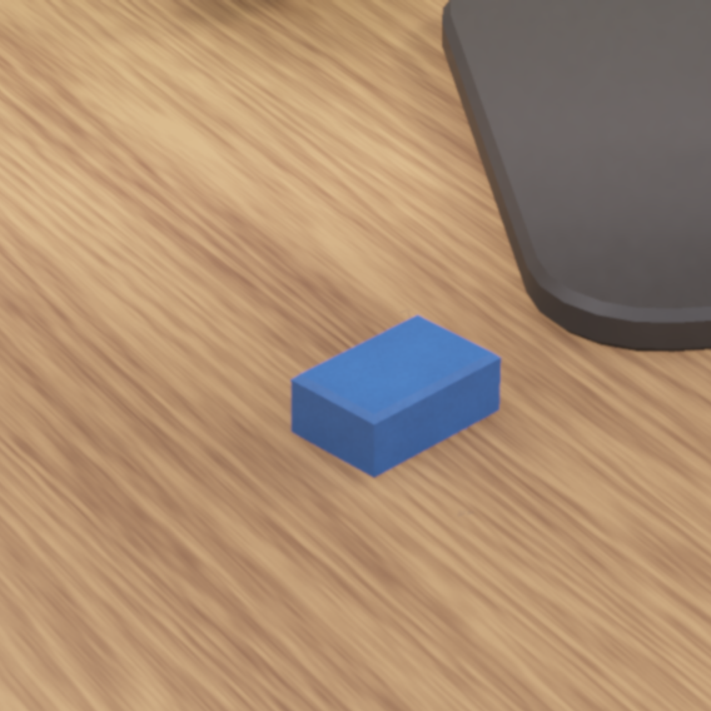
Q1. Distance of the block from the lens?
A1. 56.8 cm

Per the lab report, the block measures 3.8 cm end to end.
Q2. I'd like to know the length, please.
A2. 3.8 cm

